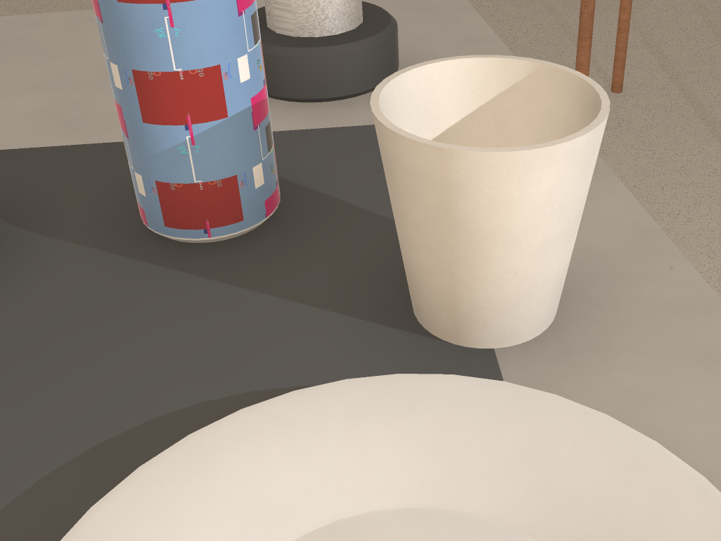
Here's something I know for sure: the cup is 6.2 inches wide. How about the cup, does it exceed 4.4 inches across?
Yes.

